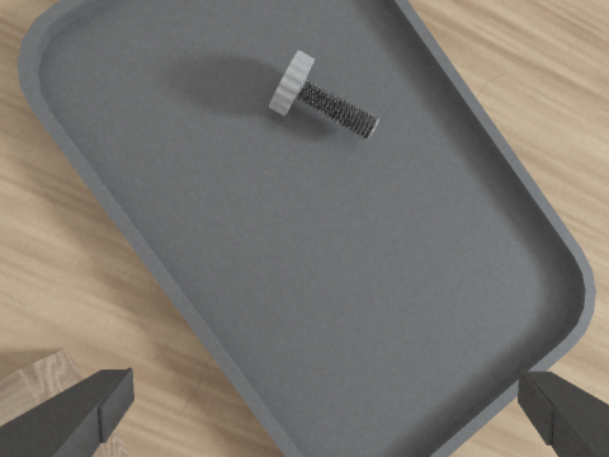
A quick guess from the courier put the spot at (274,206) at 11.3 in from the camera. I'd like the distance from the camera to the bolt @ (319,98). ~8.9 in
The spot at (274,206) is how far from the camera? ~9.3 in
